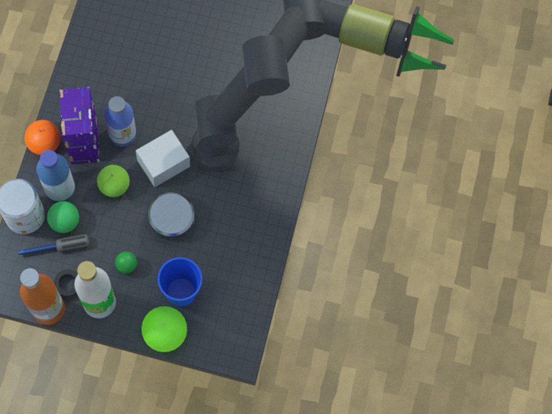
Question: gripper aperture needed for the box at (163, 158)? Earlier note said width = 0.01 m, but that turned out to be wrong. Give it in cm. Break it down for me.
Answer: Depth ~ 205.9 cm
Opposite edges: (143, 169), (182, 146)
Apparent size = sqrt((182 - 143)**2 + (169 - 146)**2) = 45 px
Focal length ~ 1110 px
Physical size = depth * apparent size / focal length = 205.9 * 45 / 1110 = 8.3 cm
